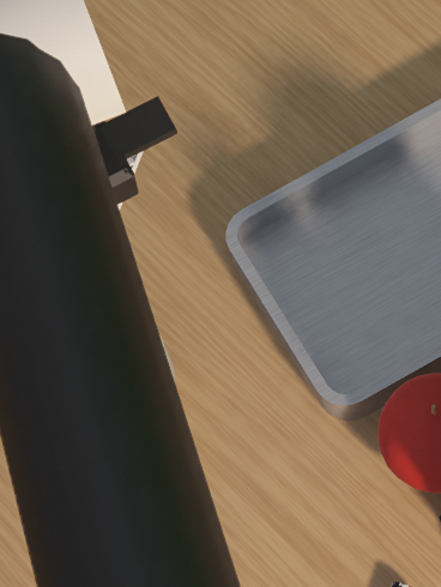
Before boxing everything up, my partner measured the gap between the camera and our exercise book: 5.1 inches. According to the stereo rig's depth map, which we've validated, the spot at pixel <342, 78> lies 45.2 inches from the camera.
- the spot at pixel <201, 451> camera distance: 42.5 inches.
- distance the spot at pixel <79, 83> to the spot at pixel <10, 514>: 18.1 inches.
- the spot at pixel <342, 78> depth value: 45.2 inches.
